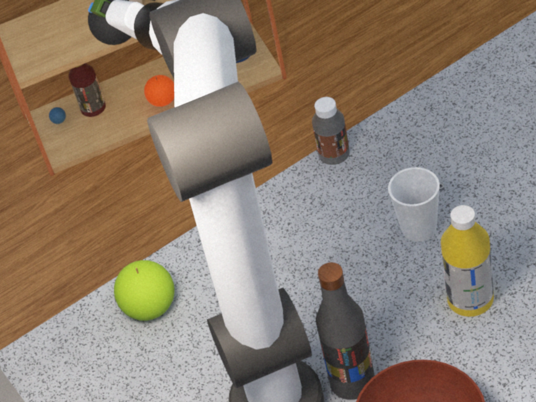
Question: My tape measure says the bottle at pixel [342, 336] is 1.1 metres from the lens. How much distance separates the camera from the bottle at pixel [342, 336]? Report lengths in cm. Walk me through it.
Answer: Depth = 110.0 cm (as stated)
There's nothing to calculate: the depth is 110.0 cm.
